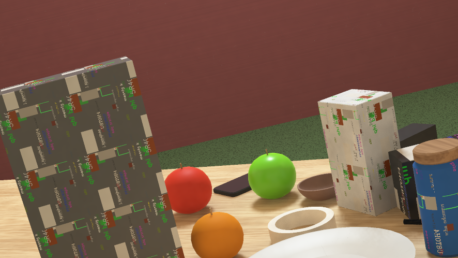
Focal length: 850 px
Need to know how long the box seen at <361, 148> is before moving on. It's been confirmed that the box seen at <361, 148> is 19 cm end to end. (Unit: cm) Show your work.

Real span ~ 19.0 cm (as stated)
No estimate is needed, so the answer is 19.0 cm.
